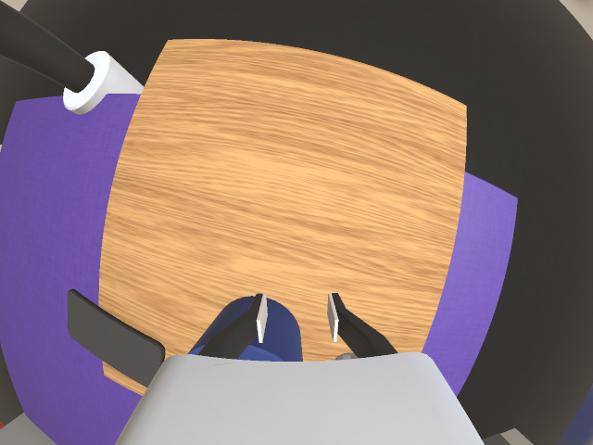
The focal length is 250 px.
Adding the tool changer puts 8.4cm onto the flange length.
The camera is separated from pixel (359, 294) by 21.7cm.
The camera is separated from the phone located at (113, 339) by 20.3cm.
